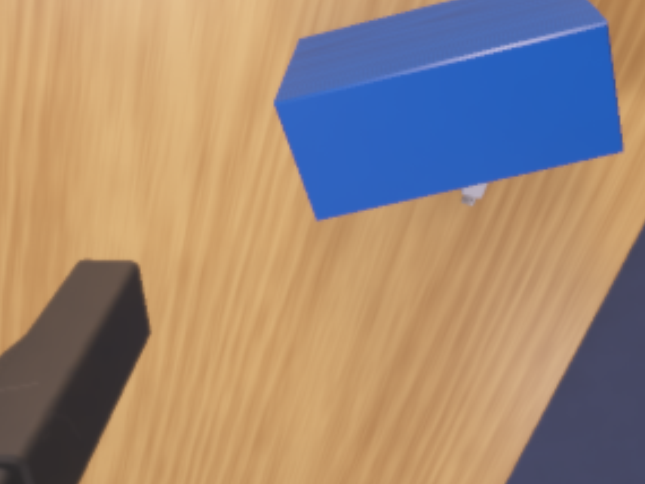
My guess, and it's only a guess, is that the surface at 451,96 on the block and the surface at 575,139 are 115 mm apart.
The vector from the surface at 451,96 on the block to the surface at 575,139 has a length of 57 mm.
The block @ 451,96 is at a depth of 283 mm.
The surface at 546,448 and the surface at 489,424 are 1102 mm apart.
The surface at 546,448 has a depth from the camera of 1506 mm.
